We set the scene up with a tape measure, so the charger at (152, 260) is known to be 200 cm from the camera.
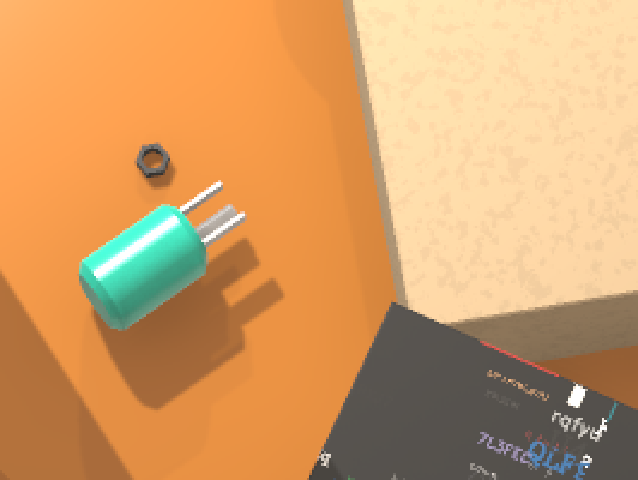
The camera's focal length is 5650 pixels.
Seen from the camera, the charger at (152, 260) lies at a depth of 200 cm.
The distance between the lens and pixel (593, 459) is 178 cm.
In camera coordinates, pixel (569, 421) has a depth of 179 cm.
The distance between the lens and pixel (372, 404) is 179 cm.
